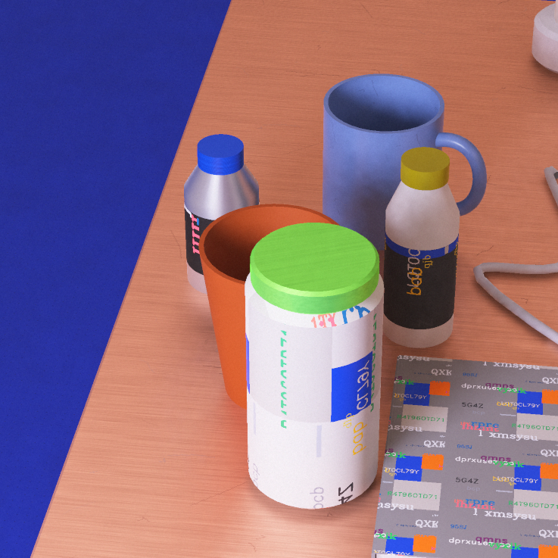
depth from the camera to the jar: 96.3 cm.
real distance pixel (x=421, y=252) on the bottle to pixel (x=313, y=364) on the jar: 17.5 cm.
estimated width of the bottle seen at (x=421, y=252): 4.5 cm.
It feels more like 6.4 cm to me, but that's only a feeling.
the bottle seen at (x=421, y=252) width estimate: 4.5 cm.
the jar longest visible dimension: 16.4 cm.
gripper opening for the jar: 7.4 cm.
